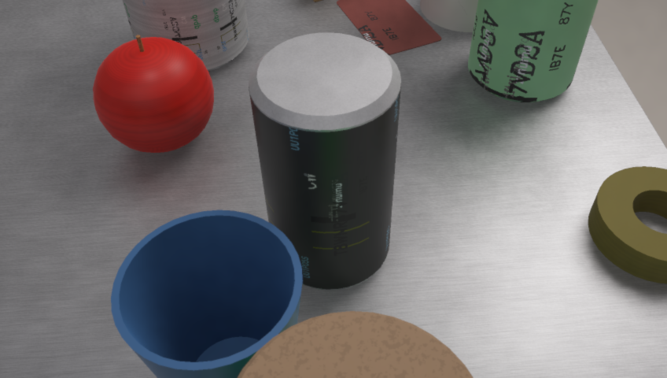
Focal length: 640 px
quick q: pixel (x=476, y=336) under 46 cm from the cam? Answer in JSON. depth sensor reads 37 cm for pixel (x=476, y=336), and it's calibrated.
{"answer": true}

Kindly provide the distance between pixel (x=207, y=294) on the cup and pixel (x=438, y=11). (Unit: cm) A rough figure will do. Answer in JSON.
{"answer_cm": 36}

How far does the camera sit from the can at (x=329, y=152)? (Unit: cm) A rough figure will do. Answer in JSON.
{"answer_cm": 30}

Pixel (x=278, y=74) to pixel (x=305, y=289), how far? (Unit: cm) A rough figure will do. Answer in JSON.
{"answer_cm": 14}

